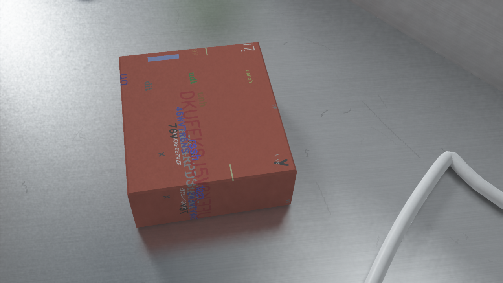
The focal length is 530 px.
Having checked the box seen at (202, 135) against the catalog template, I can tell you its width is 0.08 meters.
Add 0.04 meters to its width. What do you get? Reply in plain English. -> Going by the figure you gave, it's 0.12 meters.
